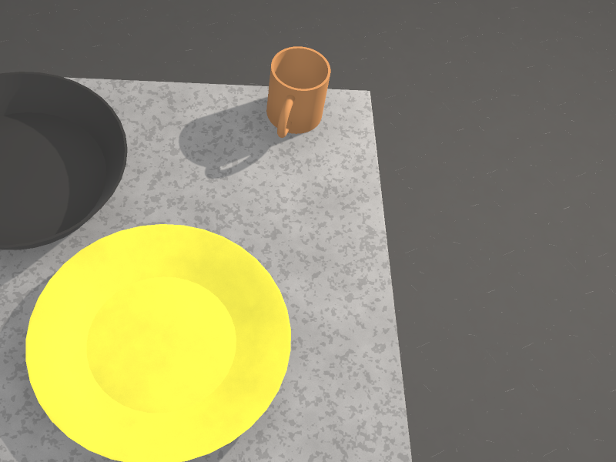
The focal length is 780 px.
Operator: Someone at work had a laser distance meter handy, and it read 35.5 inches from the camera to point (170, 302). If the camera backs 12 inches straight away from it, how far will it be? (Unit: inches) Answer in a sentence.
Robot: That comes to 47.5 inches.
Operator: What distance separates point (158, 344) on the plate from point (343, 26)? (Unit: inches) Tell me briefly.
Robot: 69.7 inches
